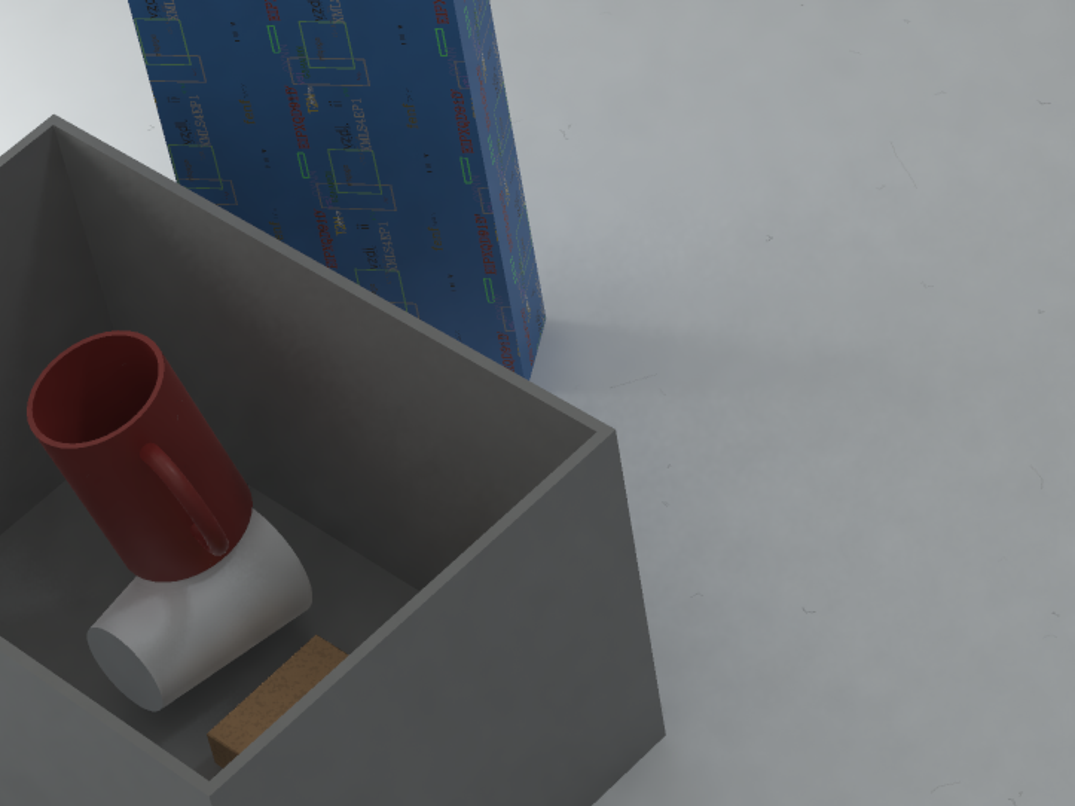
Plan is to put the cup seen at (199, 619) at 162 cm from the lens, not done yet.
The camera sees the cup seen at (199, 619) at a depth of 188 cm.
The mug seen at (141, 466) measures 7 cm across.
